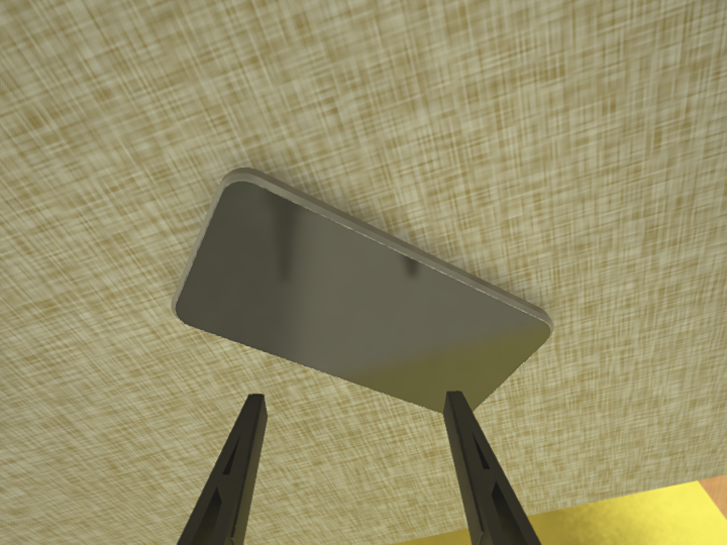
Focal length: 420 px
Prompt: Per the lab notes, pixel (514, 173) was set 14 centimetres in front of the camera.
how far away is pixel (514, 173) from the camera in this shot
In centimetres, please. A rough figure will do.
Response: You said it's 14 centimetres.

